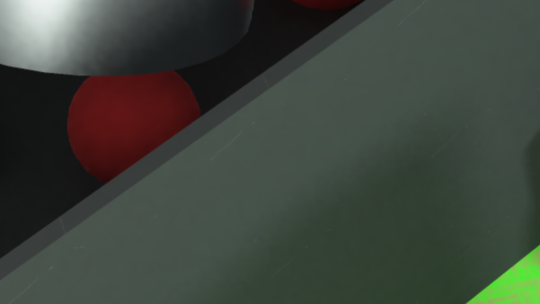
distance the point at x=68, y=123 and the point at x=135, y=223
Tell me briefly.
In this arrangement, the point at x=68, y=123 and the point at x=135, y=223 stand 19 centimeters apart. Straight line: 19 centimeters.
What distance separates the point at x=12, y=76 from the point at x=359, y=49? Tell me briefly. I get 29 centimeters.
